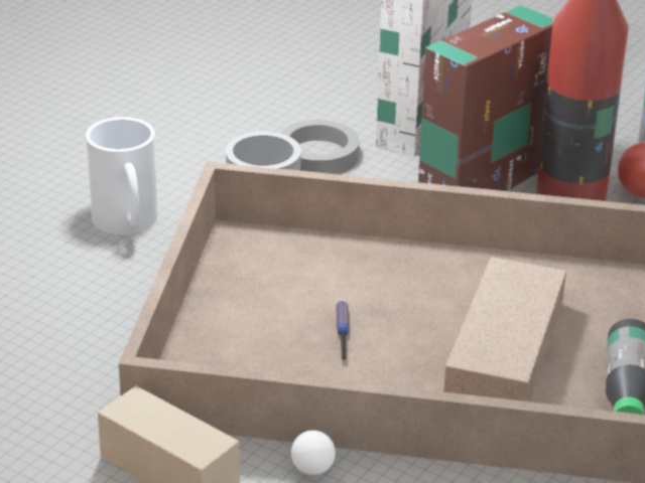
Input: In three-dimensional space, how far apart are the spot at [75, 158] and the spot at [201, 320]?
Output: They're about 0.39 m apart.
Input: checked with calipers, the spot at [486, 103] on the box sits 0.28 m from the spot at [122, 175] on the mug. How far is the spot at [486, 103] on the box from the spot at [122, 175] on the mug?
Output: 0.28 m, going by the figure you gave.
